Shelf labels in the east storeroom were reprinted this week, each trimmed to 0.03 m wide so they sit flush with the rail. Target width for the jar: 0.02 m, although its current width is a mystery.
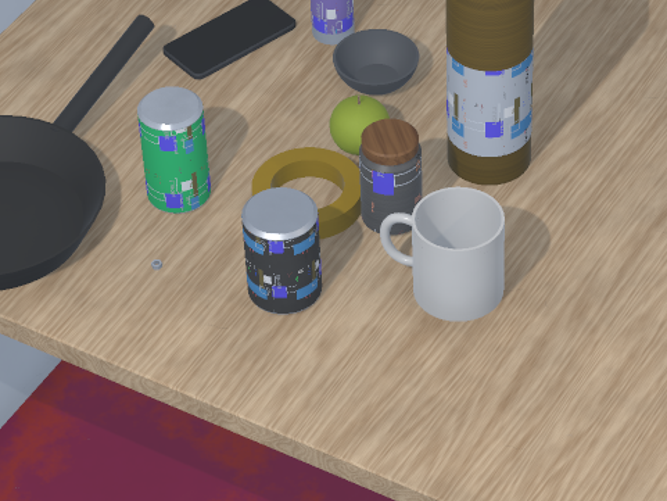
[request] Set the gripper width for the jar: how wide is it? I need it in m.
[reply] 0.06 m
